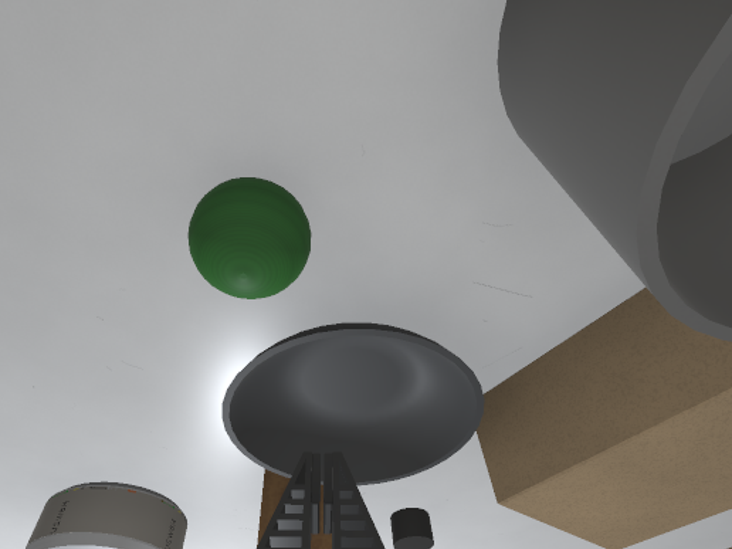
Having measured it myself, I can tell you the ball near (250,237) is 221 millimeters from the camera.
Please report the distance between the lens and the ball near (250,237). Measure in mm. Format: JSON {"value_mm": 221}
